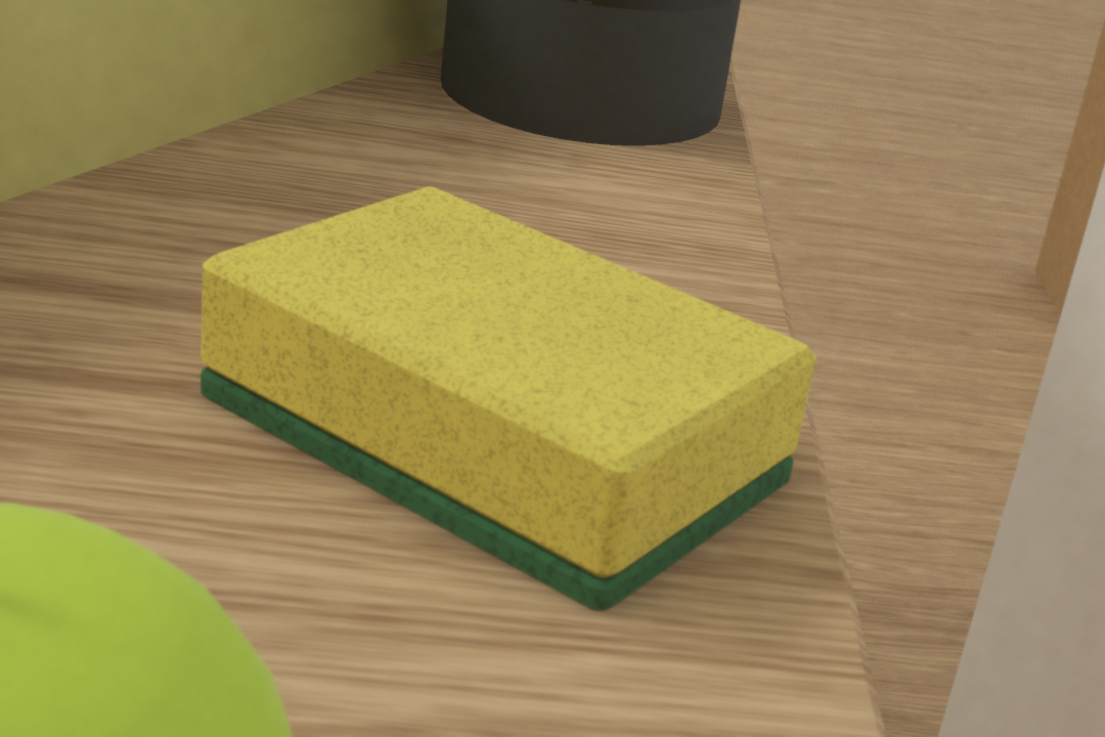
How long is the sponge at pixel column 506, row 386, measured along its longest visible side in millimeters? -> 110 mm.
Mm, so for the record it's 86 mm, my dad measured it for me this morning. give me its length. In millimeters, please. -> 86 mm.
